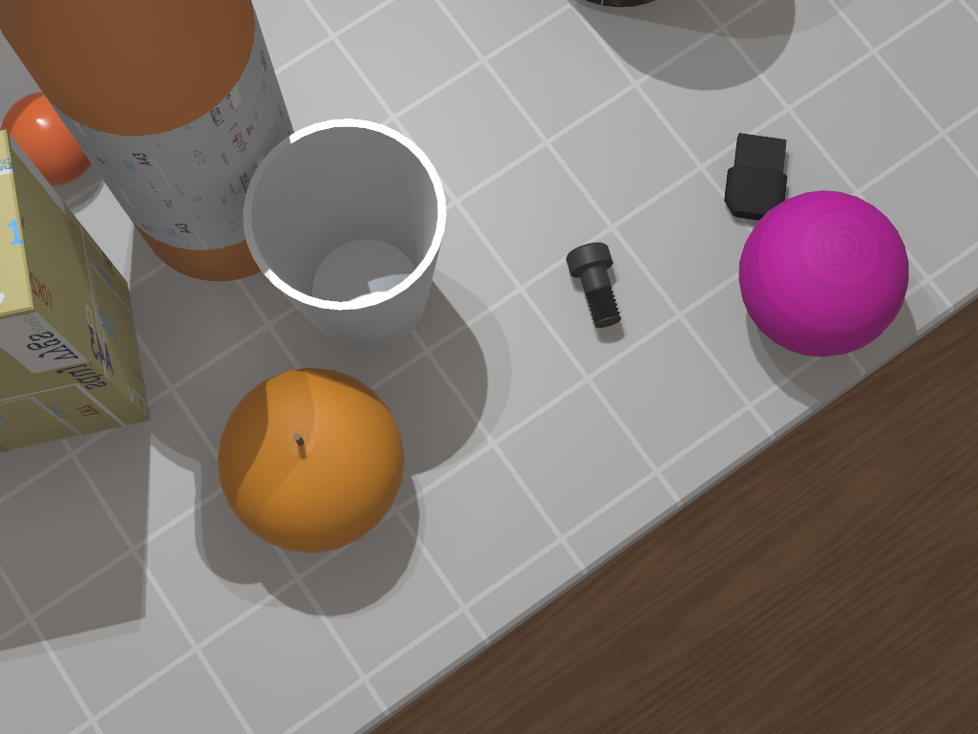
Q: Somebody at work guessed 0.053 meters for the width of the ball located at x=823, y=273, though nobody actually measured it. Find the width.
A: Around 0.065 meters.
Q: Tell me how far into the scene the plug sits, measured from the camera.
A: Around 0.604 meters.
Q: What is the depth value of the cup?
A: Around 0.593 meters.
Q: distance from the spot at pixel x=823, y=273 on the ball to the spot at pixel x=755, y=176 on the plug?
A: Around 0.082 meters.
